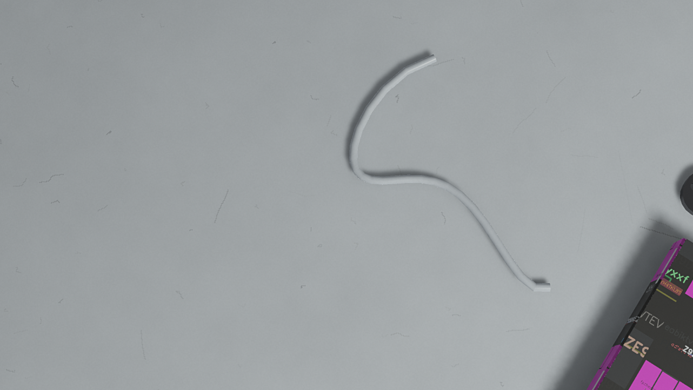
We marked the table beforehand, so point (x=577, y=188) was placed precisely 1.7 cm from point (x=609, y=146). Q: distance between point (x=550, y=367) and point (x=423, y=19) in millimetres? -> 116 millimetres
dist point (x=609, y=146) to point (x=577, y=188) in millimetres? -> 17 millimetres
